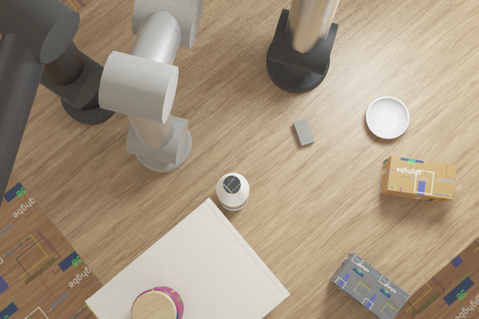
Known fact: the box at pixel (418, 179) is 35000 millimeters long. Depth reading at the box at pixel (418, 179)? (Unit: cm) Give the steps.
35000 millimeters can't be right, so I'll go by the picture.
Actual span ≈ 13.7 cm
Endpoints: (382, 174), (454, 184)
Apparent span = sqrt((454 - 382)^2 + (184 - 174)^2) = 73 px
Focal length ≈ 710 px
Depth = focal length * actual span / apparent span = 710 * 13.7 / 73 = 133.2 cm
